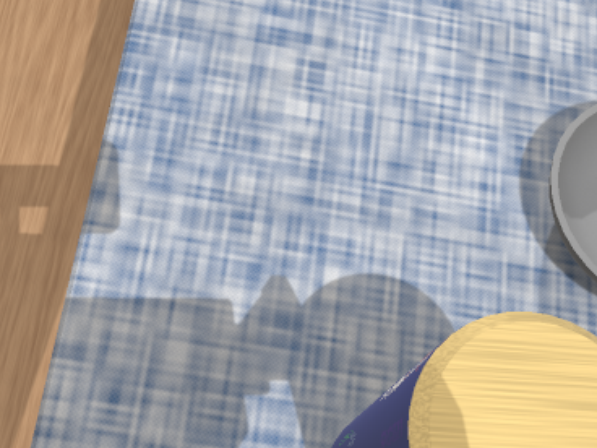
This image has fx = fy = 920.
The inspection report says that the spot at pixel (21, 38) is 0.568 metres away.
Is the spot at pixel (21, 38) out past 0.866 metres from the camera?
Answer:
Nope.
